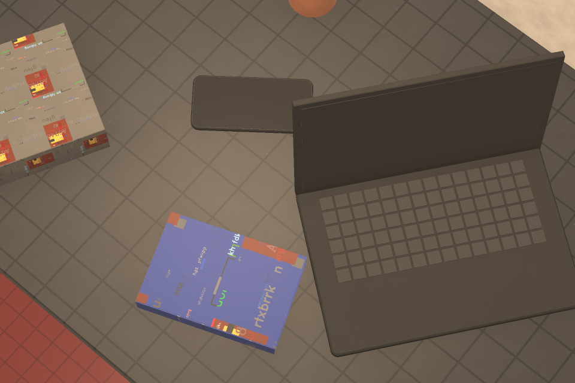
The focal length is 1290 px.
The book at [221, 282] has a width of 0.12 m.
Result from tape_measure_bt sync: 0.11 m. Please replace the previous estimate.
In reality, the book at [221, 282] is 0.11 m wide.
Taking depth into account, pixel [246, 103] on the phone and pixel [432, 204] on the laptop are 0.24 m apart.
